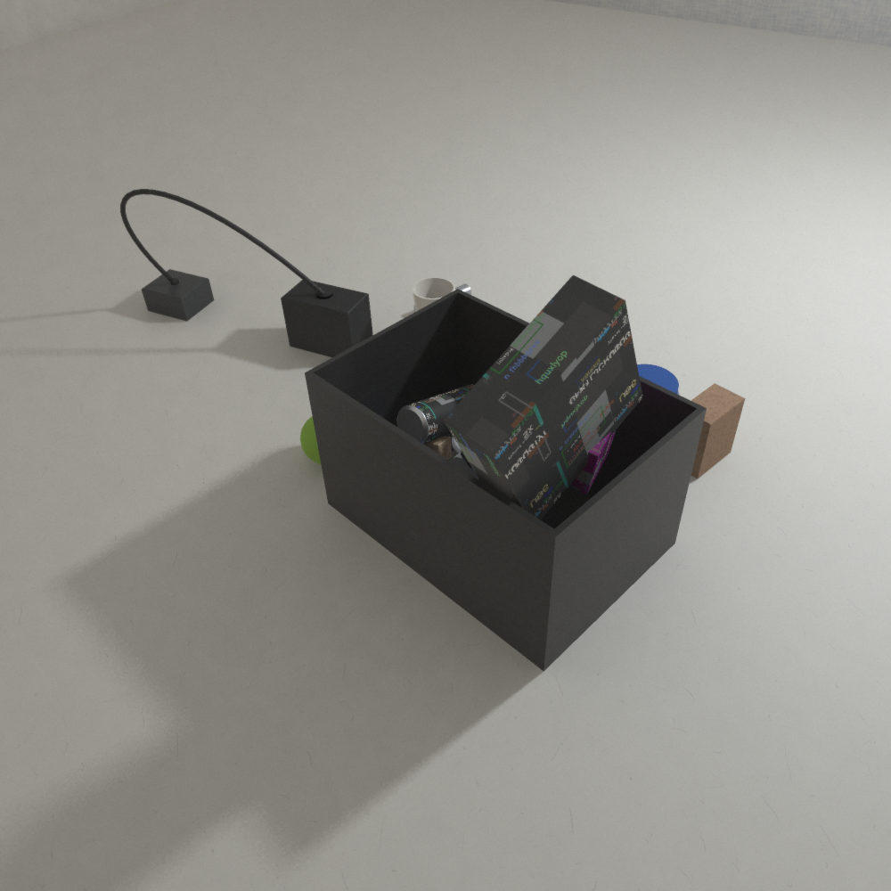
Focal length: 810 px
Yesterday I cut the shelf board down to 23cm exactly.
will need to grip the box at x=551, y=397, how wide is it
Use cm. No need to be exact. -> 22cm.
